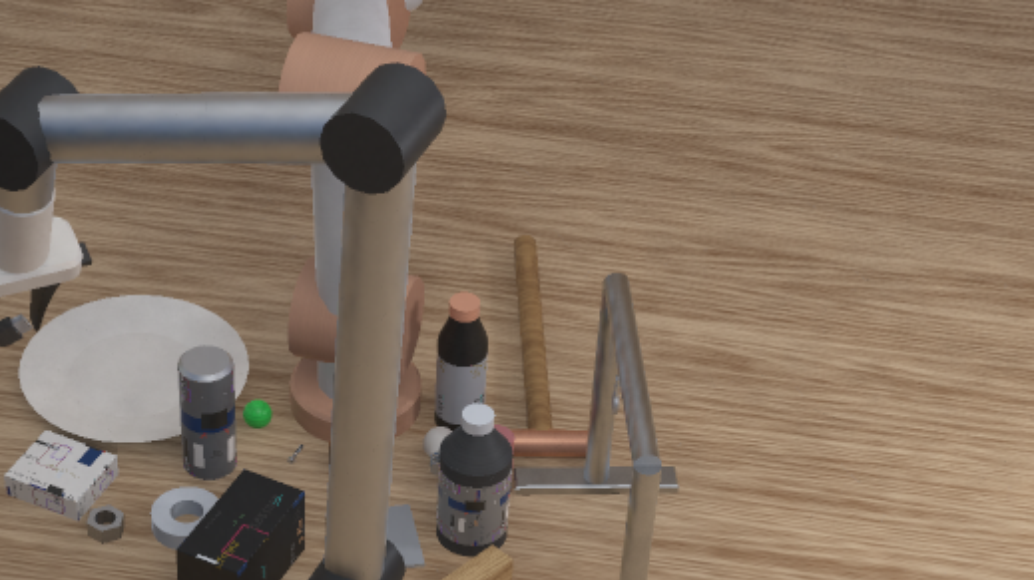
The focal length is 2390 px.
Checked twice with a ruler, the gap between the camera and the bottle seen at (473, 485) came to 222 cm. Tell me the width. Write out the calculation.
Distance from the camera ≈ 222.0 cm, as given
Edges: (440, 478), (509, 482)
Apparent size = sqrt((509 - 440)^2 + (482 - 478)^2) = 69 px
Actual size = distance from the camera * apparent size / focal length = 222.0 * 69 / 2390 = 6.4 cm
